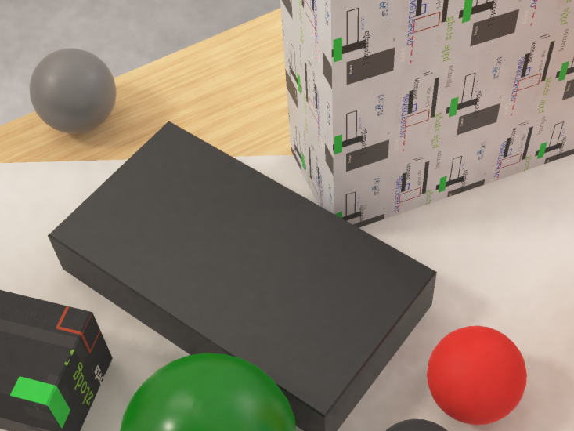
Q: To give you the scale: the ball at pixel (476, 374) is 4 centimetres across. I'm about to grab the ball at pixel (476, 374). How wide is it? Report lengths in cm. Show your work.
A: Real size ≈ 4.0 cm (as stated)
So the width is 4.0 cm.
